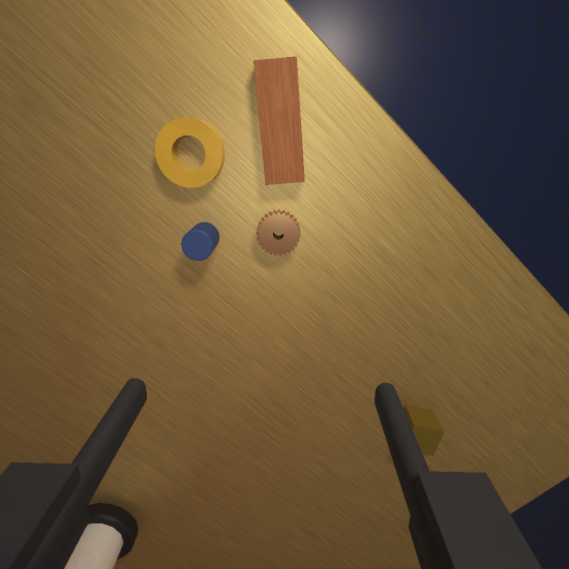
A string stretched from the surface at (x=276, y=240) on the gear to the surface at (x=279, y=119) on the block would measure 112 mm.
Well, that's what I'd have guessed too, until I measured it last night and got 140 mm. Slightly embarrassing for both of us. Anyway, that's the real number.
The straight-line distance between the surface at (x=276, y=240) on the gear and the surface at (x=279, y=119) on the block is 140 mm.
